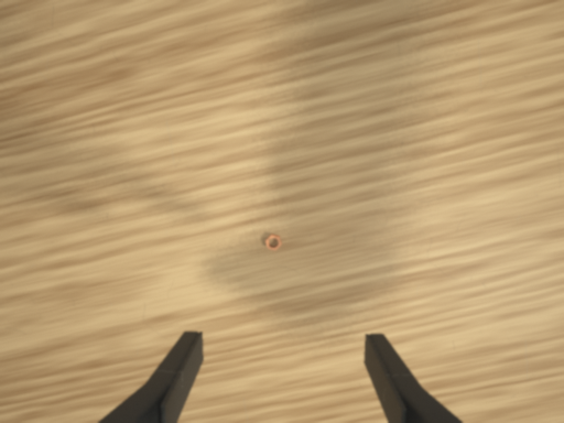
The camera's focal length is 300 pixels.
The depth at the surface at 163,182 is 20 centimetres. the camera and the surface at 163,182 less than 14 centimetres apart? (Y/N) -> N
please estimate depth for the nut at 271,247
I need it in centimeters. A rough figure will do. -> 20
